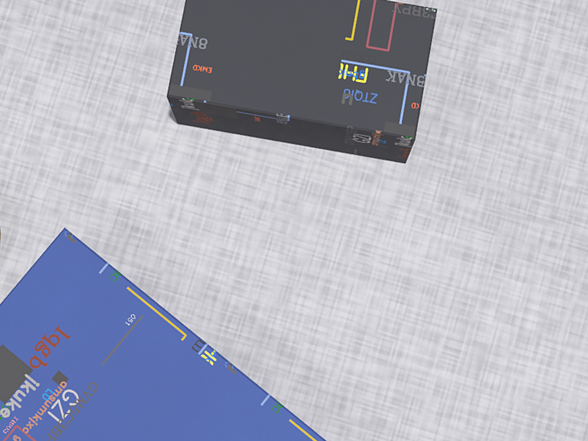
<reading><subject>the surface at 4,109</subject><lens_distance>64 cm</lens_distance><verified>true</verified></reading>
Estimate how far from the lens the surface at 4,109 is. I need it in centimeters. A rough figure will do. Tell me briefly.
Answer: That's 64 cm.
